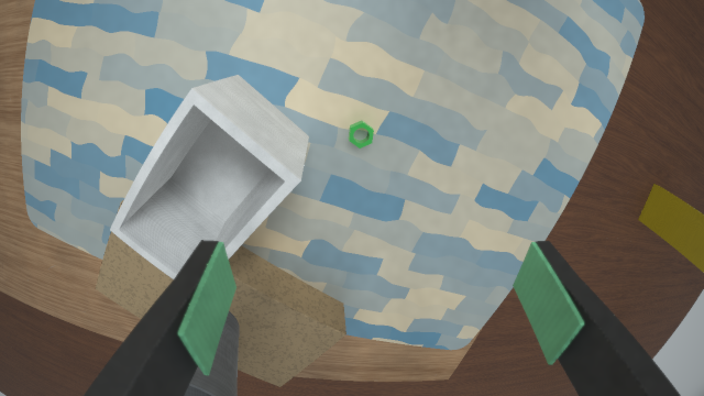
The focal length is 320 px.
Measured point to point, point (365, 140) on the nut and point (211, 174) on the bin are 4.6 in apart.
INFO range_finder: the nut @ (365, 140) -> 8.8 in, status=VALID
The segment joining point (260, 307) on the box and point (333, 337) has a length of 2.7 in.
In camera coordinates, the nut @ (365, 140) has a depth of 8.8 in.
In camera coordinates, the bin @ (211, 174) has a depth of 8.9 in.
